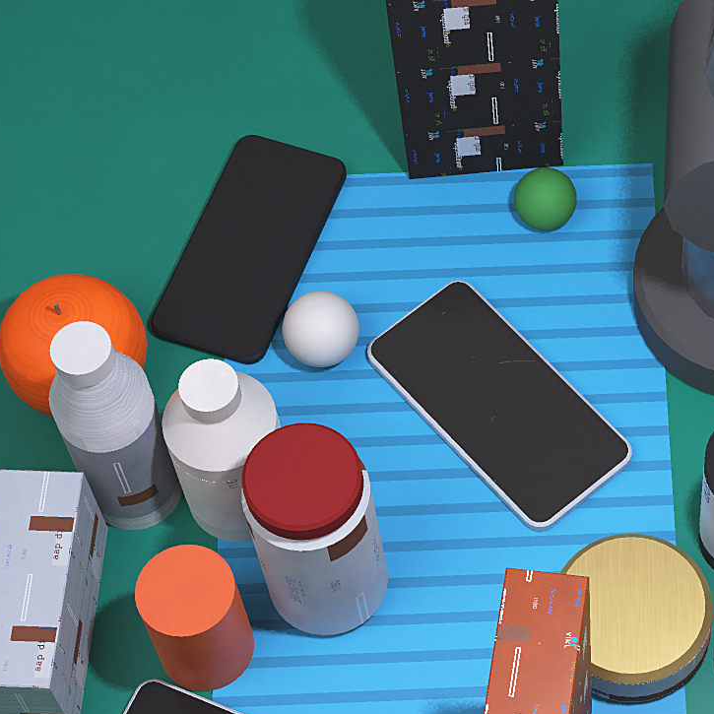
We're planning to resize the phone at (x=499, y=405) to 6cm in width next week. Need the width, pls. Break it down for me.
Distance ~ 134.9 cm
Opposite edges: (452, 448), (545, 359)
Size in the image = sqrt((545 - 452)**2 + (448 - 359)**2) = 129 px
Focal length ~ 2420 px
Actual size = distance * size in the image / focal length = 134.9 * 129 / 2420 = 7.2 cm
